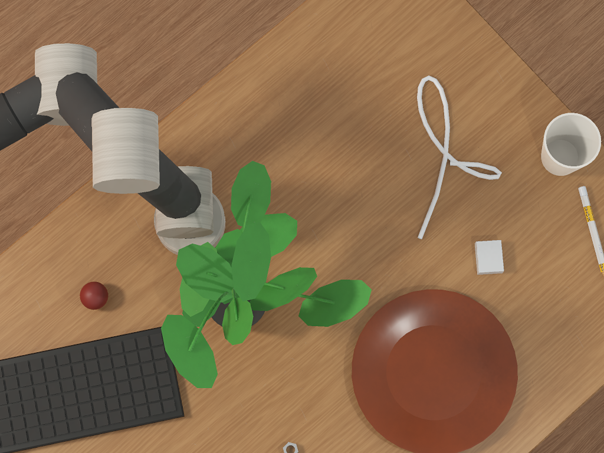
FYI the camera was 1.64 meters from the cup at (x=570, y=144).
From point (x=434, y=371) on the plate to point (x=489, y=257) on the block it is 0.14 meters.
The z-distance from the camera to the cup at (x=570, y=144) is 1.64 meters.
